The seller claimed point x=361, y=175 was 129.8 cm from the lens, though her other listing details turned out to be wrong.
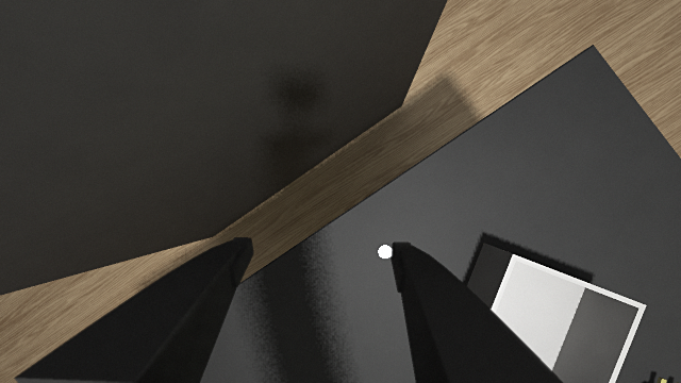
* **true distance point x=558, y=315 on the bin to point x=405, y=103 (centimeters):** 112.4
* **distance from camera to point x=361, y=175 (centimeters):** 135.1
